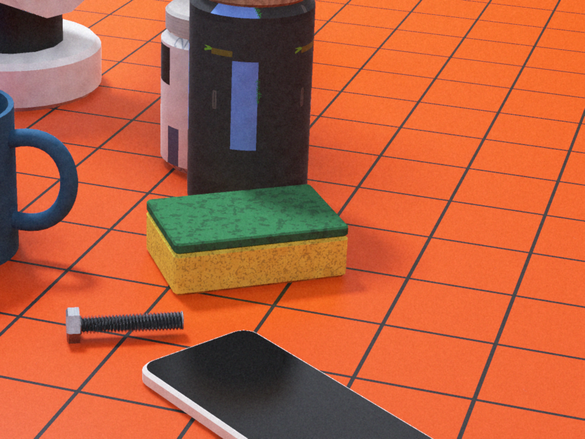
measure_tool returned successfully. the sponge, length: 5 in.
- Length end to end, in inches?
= 5
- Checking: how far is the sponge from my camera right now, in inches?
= 35.3
